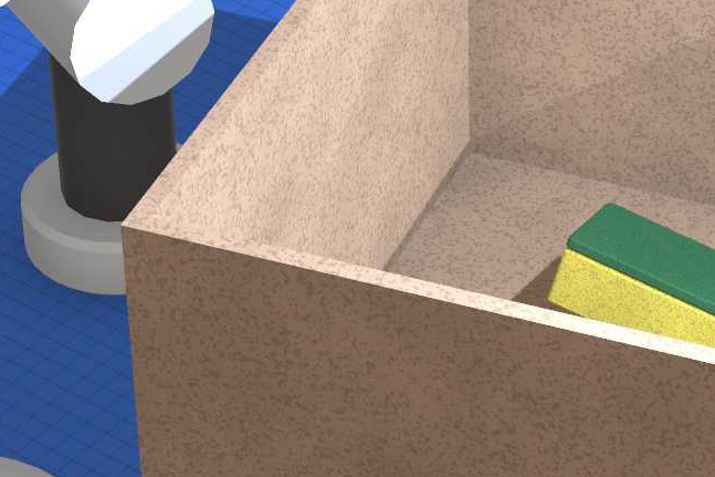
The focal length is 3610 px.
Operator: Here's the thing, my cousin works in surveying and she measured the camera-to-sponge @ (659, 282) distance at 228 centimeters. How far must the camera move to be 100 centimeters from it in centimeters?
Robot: It works out to 128 centimeters.
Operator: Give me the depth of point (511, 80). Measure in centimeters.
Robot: 251 centimeters.
